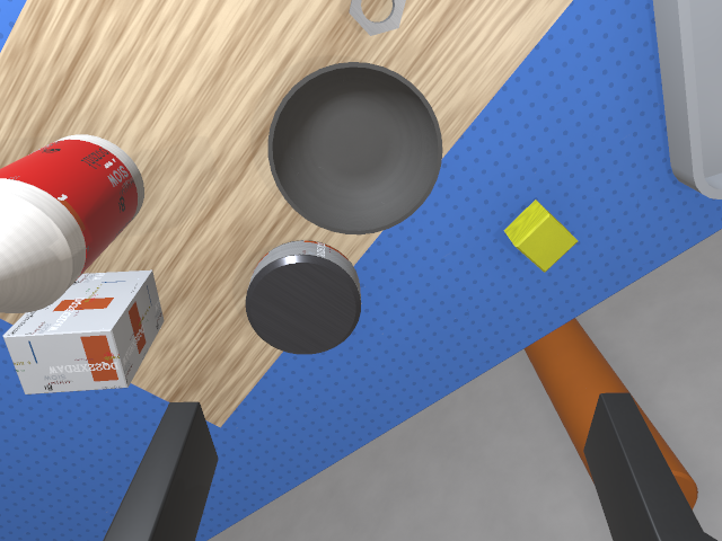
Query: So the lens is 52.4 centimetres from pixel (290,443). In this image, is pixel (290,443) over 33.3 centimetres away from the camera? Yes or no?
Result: Yes
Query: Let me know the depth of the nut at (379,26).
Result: 35.4 centimetres
